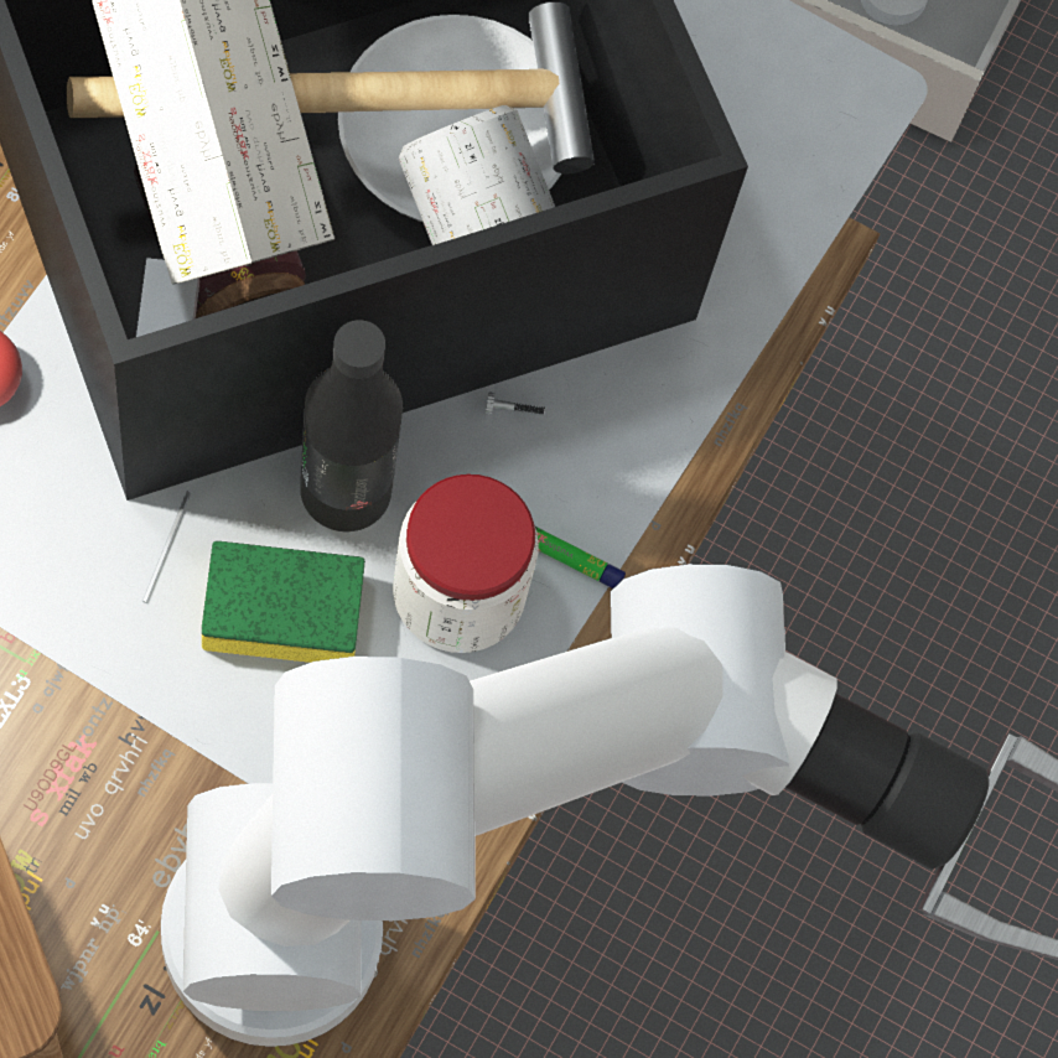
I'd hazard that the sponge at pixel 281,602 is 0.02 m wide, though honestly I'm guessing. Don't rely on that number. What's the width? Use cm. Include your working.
Distance from the camera ≈ 190.9 cm
Edges: (206, 595), (358, 612)
Span in the image = √((358 − 206)² + (612 − 595)²) = 153 px
Focal length ≈ 3030 px
Physical span = distance from the camera × span in the image ÷ focal length = 190.9 × 153 ÷ 3030 = 9.6 cm
